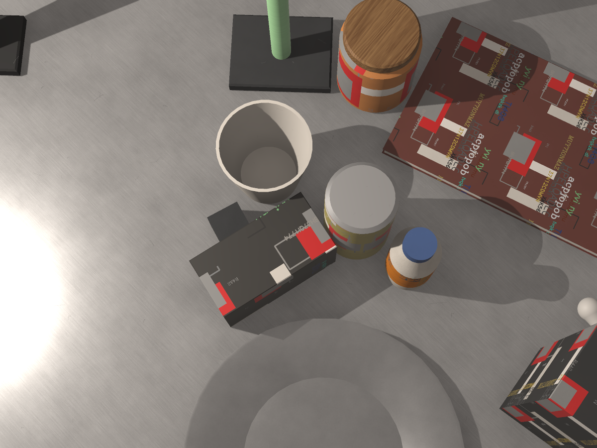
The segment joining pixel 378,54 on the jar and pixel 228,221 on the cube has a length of 21.5 cm.
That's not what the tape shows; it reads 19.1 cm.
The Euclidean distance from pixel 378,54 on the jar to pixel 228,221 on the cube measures 19.1 cm.
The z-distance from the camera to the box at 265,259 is 75.4 cm.
